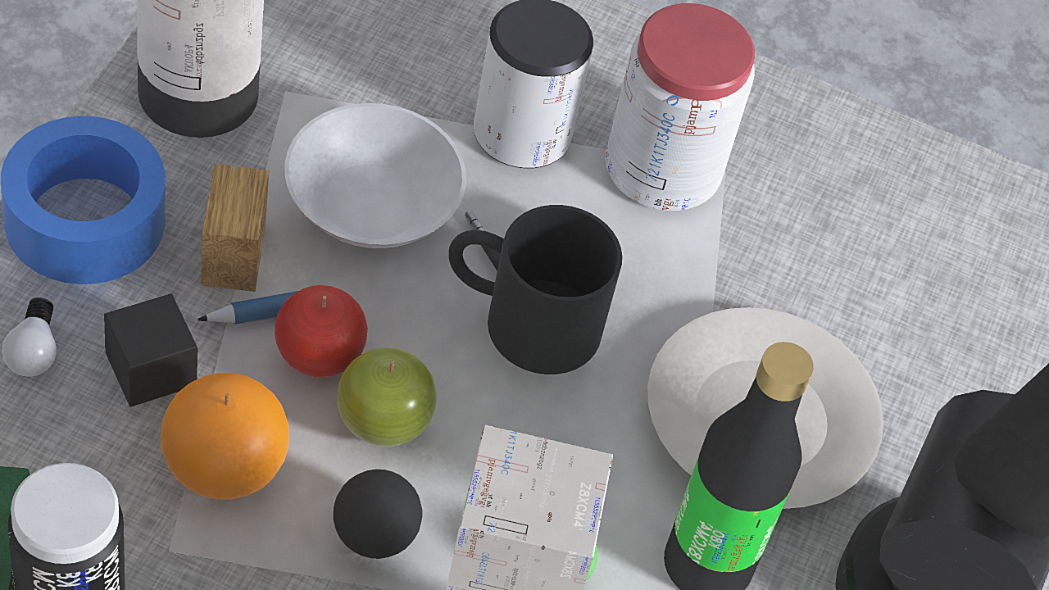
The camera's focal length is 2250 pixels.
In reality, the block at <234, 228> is 4 cm wide.
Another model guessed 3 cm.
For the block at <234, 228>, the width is 4 cm.
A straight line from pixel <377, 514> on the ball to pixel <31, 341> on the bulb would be 26 cm long.
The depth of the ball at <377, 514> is 140 cm.
